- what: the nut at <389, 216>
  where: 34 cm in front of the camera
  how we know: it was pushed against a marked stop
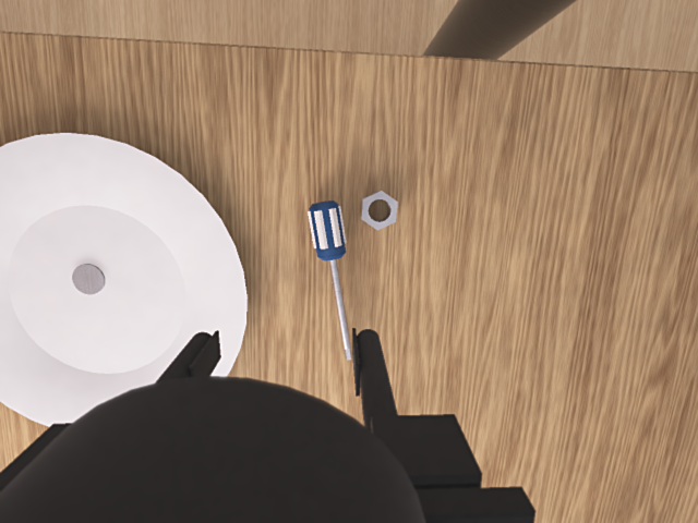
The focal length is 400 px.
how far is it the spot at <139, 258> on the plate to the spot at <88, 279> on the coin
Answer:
I get 4.9 cm.
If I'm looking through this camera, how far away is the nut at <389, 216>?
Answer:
34 cm from the camera.
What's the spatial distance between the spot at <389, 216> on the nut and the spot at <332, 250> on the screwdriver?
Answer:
I get 5.7 cm.
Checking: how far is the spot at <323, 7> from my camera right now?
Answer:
The camera is 101.4 cm from the spot at <323, 7>.
